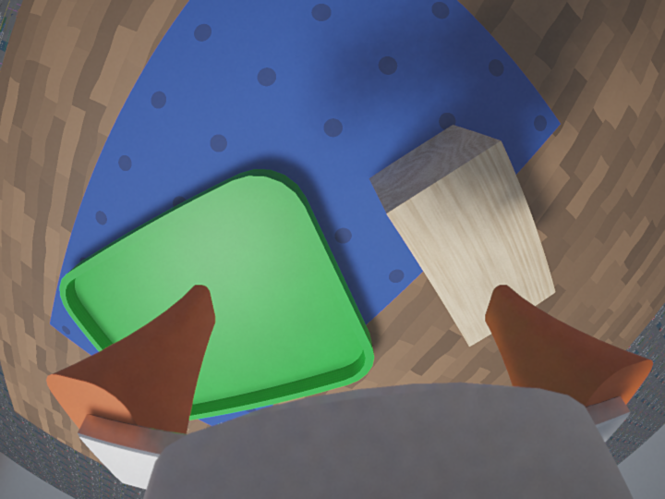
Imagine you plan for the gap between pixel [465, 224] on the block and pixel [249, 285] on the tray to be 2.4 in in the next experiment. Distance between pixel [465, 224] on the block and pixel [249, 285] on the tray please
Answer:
about 5.5 in
